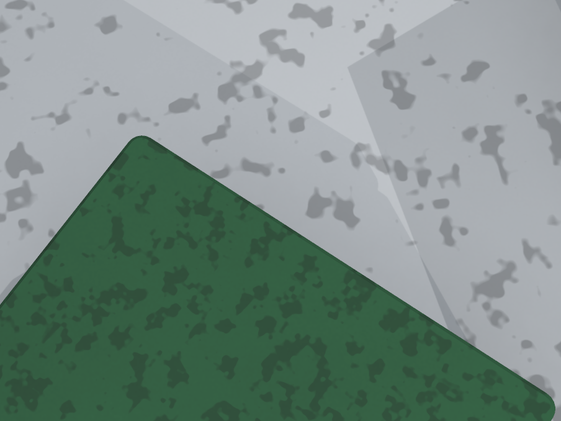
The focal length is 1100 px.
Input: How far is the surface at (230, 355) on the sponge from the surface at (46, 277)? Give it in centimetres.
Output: 4.4 centimetres
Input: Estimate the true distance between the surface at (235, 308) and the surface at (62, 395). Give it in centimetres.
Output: 4.1 centimetres
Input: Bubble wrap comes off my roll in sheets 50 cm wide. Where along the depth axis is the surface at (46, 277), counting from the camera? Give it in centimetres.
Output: 23.7 centimetres
